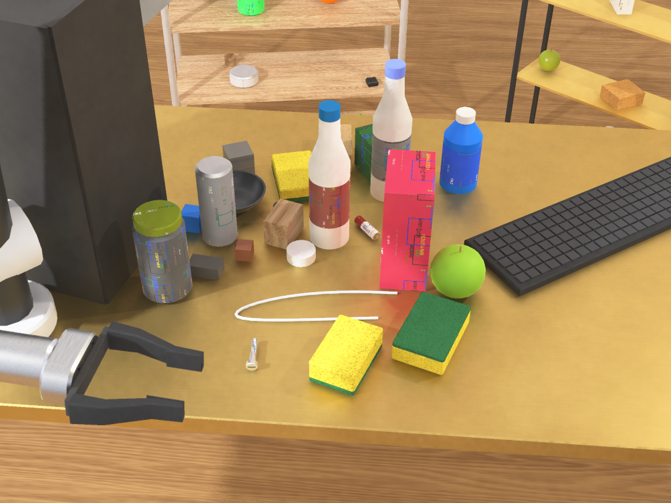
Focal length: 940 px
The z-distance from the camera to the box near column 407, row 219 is 125 centimeters.
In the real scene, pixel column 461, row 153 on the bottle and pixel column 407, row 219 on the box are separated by 26 centimeters, point to point.
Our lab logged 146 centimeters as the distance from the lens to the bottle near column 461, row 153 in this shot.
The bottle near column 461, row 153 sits 146 centimeters from the camera.
